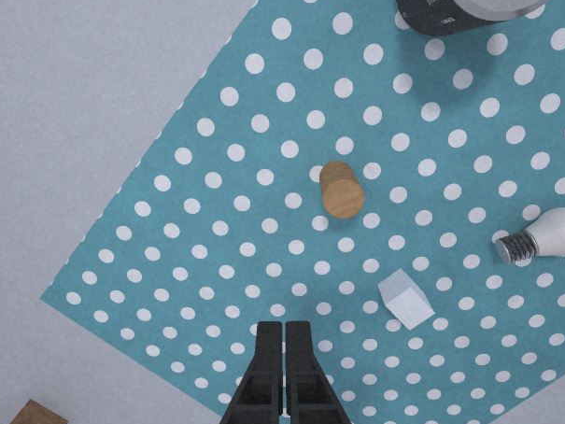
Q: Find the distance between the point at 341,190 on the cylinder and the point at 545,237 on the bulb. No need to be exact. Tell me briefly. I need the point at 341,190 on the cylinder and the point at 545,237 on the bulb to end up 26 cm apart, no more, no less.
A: I get 19 cm.
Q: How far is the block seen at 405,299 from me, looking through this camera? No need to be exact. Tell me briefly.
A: The block seen at 405,299 sits about 35 cm away.
